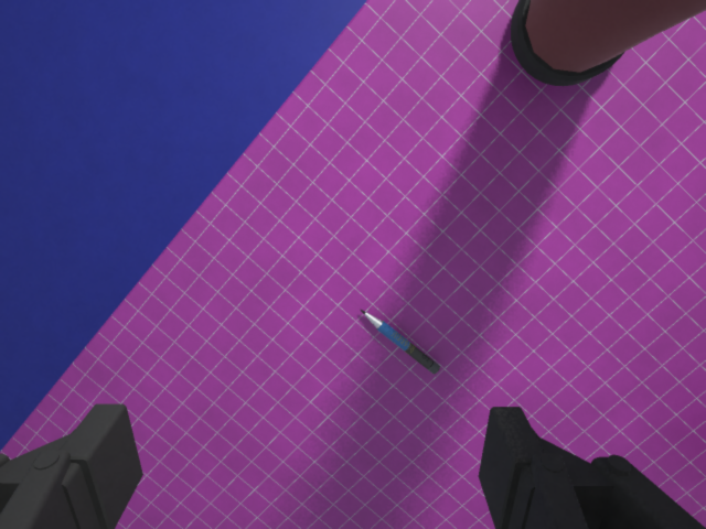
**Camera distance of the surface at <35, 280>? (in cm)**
115.8

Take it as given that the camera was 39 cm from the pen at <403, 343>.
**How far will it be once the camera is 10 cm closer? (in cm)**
29

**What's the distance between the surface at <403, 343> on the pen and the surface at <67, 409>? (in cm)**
35.3

